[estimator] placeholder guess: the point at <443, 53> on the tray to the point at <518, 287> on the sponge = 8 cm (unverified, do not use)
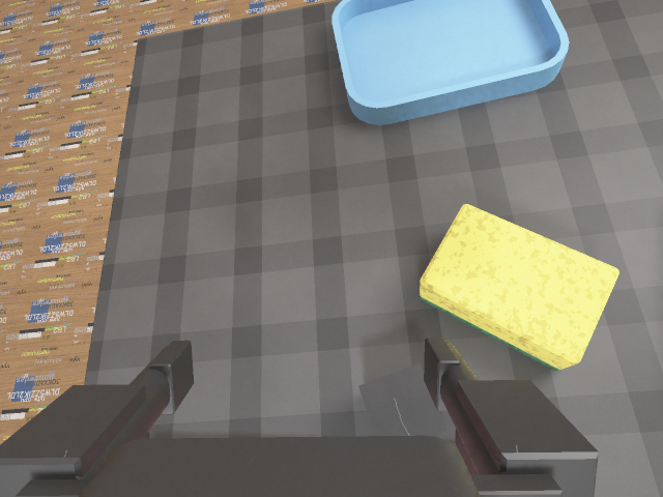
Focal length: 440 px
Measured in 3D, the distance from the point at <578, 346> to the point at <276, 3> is 142 cm.
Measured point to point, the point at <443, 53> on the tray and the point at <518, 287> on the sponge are 20 cm apart.
